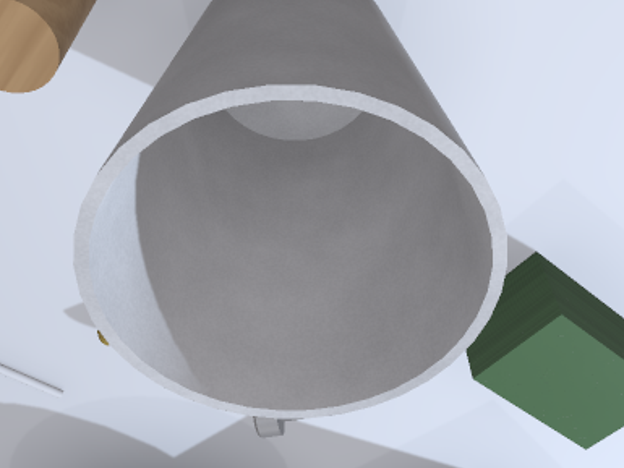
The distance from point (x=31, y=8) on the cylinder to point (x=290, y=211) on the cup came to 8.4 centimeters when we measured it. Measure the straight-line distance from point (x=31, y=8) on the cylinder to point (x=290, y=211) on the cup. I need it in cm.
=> It's 8.4 centimeters.
